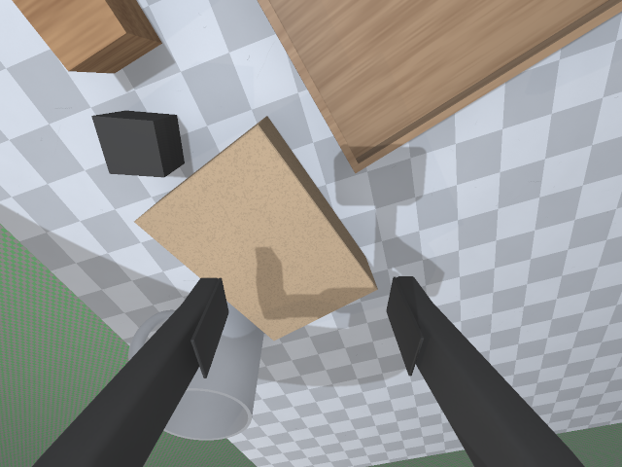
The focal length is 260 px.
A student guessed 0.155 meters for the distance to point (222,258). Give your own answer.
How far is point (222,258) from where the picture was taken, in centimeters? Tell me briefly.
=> Measured from the camera, point (222,258) is 19.7 centimeters away.
